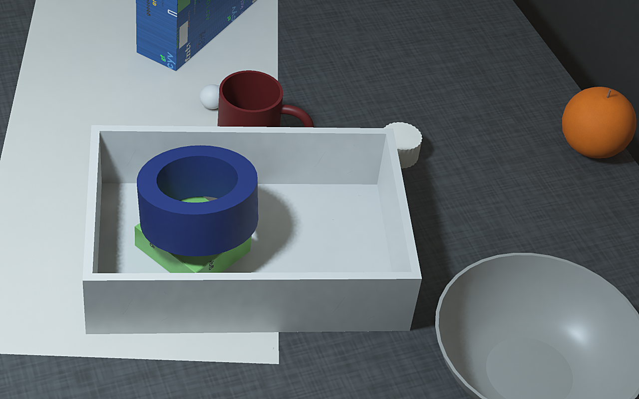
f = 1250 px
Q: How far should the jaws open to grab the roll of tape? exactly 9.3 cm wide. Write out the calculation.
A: Physical size ≈ 9.3 cm, as given
No estimate is needed, so the answer is 9.3 cm.
